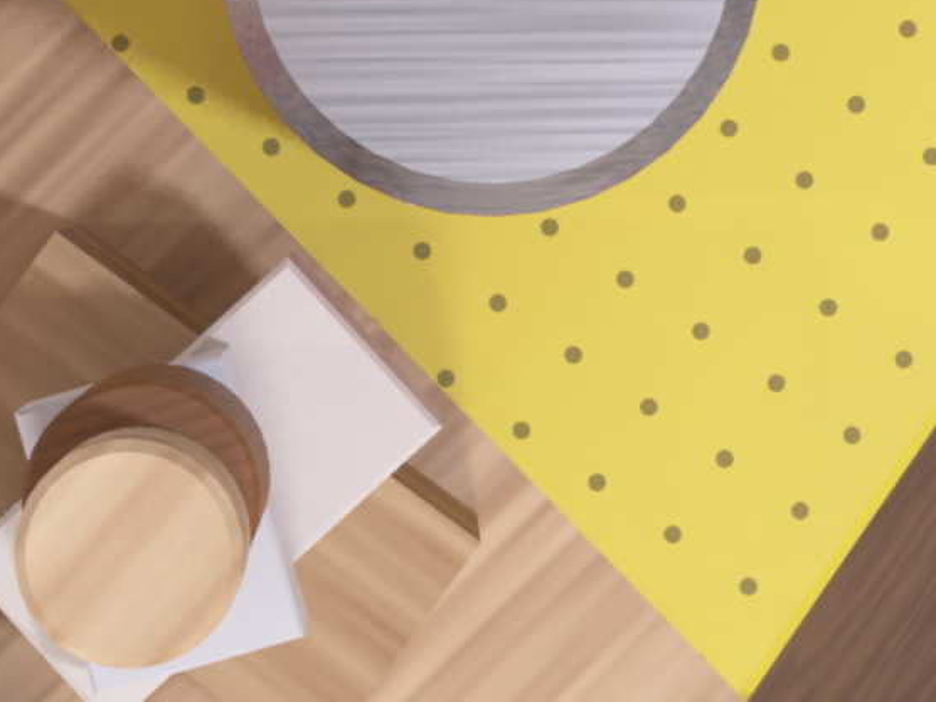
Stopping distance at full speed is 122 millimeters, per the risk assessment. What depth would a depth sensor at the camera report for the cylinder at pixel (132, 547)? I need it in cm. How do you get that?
Real size ~ 2.8 cm
Endpoints: (48, 633), (220, 462)
Size in the image = sqrt((220 - 48)**2 + (633 - 462)**2) = 243 px
Focal length ~ 4350 px
Depth = focal length * real size / size in the image = 4350 * 2.8 / 243 = 50.1 cm
